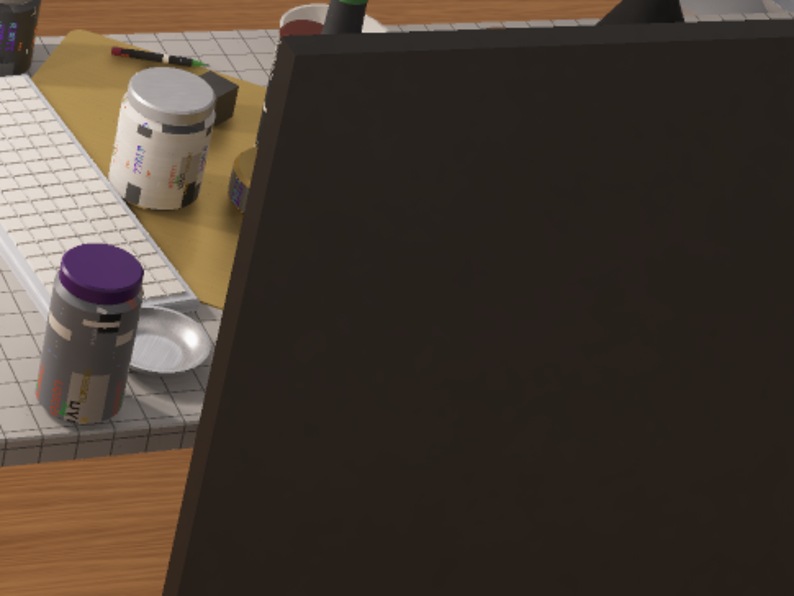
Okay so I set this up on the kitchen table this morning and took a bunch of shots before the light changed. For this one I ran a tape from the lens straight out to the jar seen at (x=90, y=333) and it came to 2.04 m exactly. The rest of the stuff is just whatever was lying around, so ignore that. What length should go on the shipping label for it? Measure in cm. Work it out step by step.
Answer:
Distance from the camera ≈ 204.0 cm (your figure)
Edge pixels: (72, 423), (107, 244)
Apparent size = √((107 − 72)² + (423 − 244)²) = 182 px
Focal length ≈ 2680 px
Physical size = distance from the camera × apparent size ÷ focal length = 204.0 × 182 ÷ 2680 = 13.9 cm
